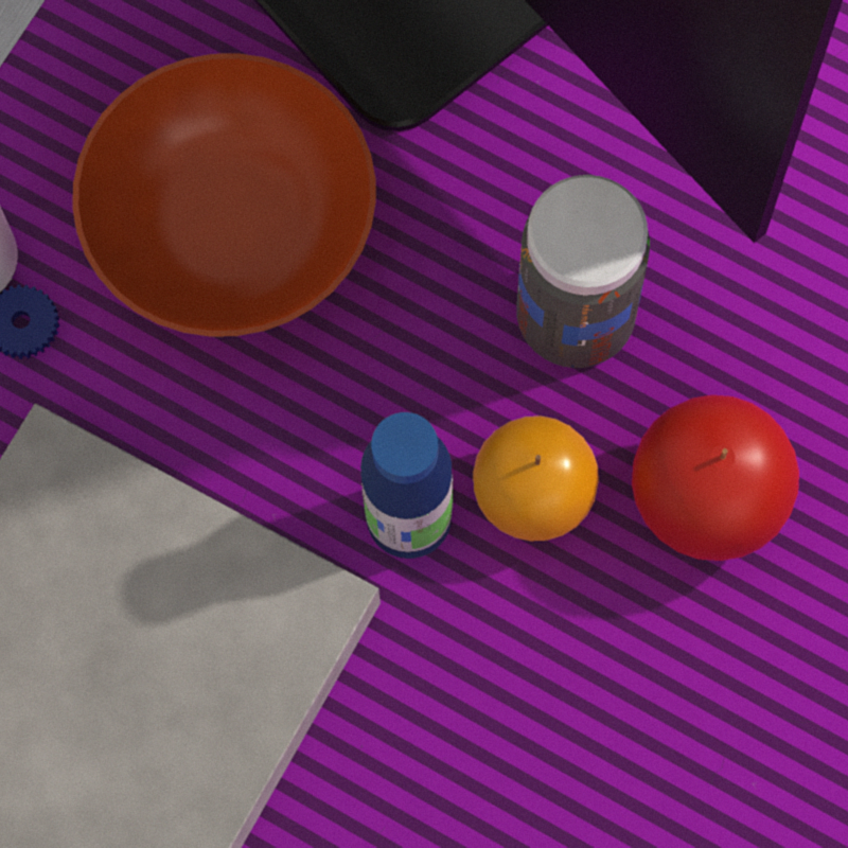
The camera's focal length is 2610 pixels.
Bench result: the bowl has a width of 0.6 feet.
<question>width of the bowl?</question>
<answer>0.6 feet.</answer>
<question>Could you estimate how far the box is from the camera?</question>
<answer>5 feet.</answer>
